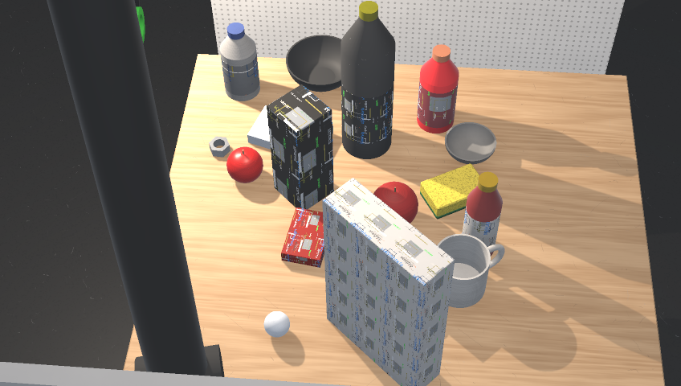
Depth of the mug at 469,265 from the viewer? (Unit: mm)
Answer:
about 1676 millimeters
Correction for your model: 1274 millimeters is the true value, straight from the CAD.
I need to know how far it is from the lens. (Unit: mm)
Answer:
1274 millimeters
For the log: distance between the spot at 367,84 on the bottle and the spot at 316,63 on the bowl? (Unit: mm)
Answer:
about 234 millimeters
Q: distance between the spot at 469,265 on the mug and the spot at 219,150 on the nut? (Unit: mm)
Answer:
about 365 millimeters
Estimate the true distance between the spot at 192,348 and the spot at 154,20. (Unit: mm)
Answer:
about 1570 millimeters
